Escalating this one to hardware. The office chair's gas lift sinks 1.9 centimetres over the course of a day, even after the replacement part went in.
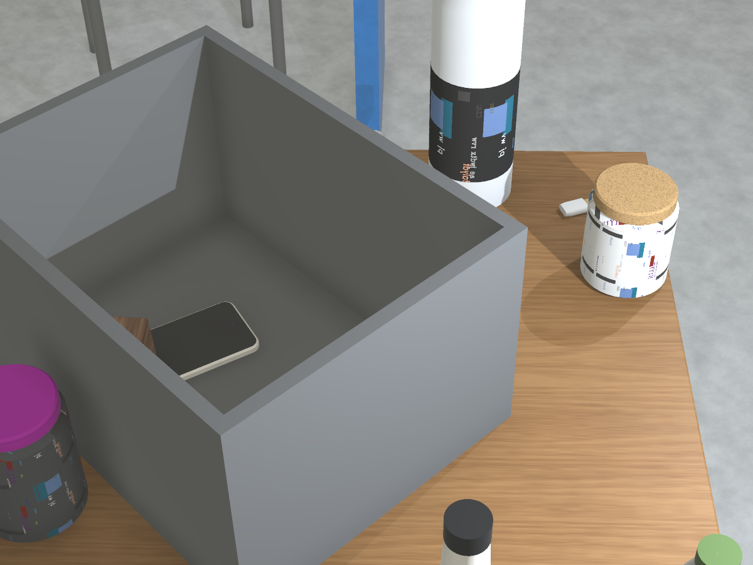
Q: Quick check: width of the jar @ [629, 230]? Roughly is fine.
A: 8 centimetres
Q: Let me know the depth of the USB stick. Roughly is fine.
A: 135 centimetres
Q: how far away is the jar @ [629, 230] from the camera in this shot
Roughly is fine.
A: 120 centimetres
